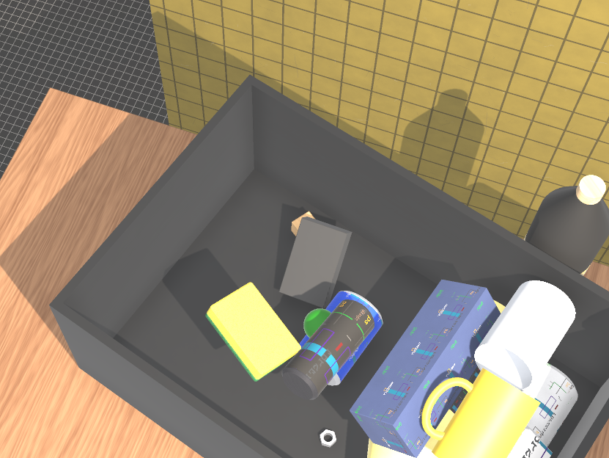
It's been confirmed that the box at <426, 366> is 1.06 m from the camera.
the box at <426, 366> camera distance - 1.06 m
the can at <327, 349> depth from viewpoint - 1.1 m
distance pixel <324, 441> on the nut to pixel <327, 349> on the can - 0.14 m
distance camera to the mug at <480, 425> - 1.02 m
